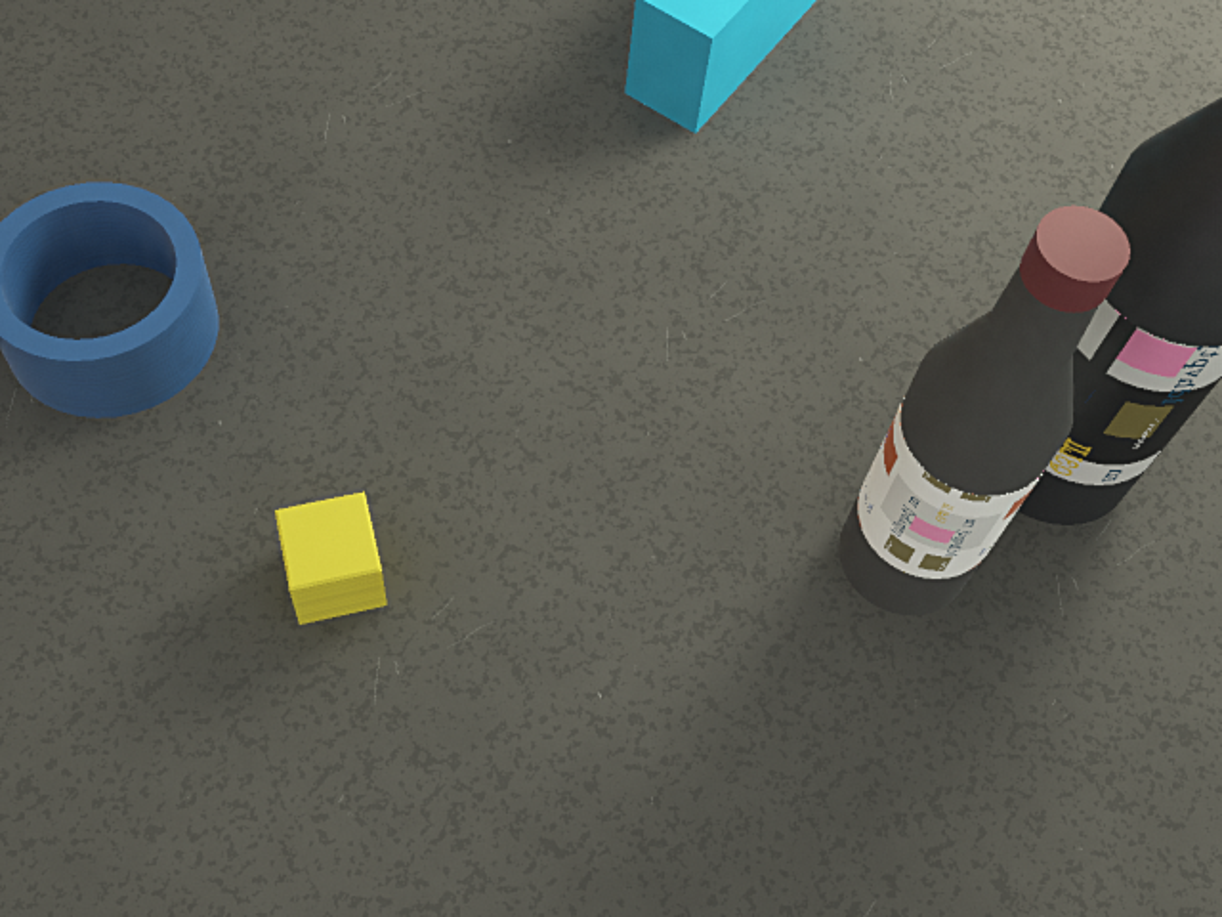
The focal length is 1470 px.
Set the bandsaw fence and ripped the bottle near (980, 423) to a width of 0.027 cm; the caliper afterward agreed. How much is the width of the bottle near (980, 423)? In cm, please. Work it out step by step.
0.027 cm can't be right, so I'll go by the picture.
Distance from the camera: about 53.8 cm
Endpoints: (920, 362), (1054, 454)
Apparent size = sqrt((1054 - 920)^2 + (454 - 362)^2) = 163 px
Physical size = distance from the camera * apparent size / focal length = 53.8 * 163 / 1470 = 6.0 cm
